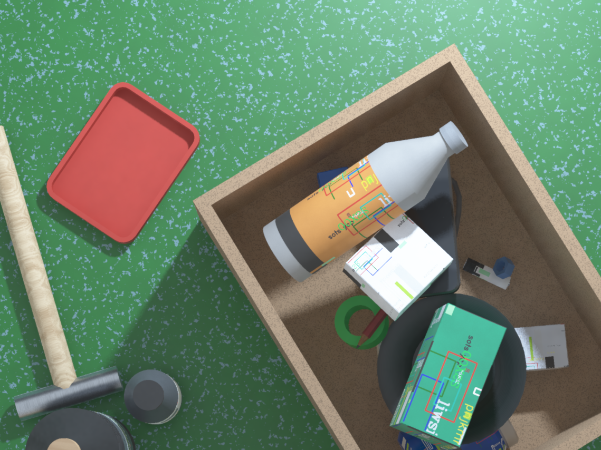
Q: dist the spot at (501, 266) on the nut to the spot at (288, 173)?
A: 24 cm.
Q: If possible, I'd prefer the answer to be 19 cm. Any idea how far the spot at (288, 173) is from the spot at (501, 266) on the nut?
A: 24 cm.
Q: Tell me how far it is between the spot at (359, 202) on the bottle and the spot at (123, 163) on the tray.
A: 31 cm.
